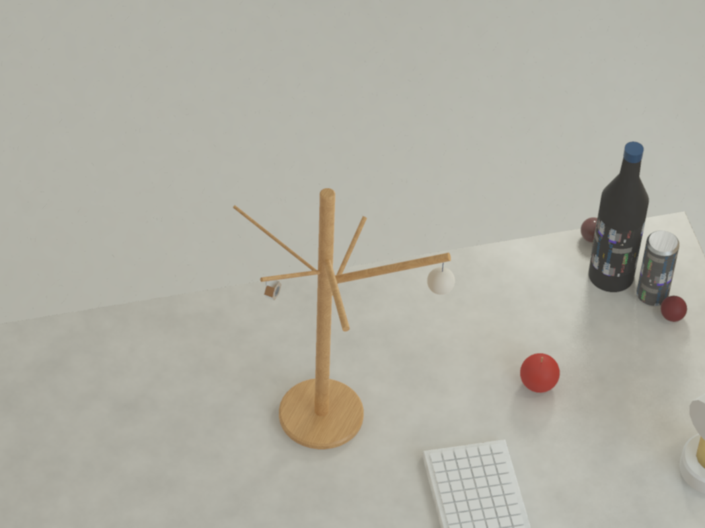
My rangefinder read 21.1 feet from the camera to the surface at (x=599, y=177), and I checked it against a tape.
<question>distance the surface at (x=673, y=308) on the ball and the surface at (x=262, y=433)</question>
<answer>I get 3.1 feet.</answer>
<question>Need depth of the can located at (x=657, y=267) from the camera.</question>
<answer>It's 15.9 feet away.</answer>
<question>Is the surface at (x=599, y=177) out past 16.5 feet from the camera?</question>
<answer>yes</answer>
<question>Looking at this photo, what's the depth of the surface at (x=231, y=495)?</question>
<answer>It's 15.1 feet away.</answer>
